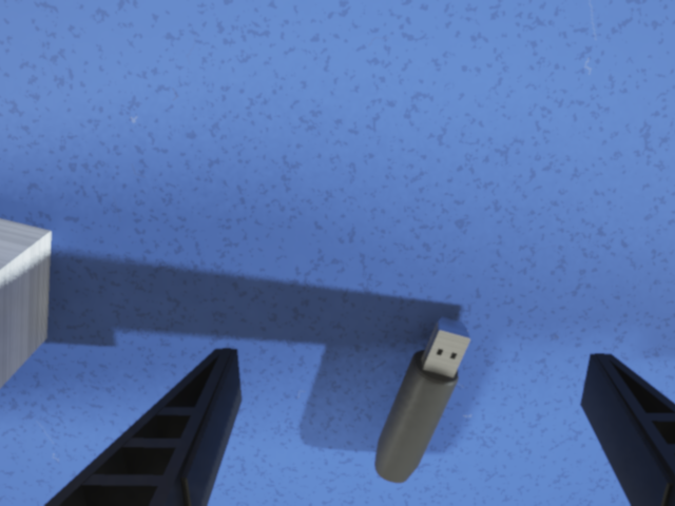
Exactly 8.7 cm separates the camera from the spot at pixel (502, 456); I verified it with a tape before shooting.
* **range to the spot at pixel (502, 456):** 8.7 cm
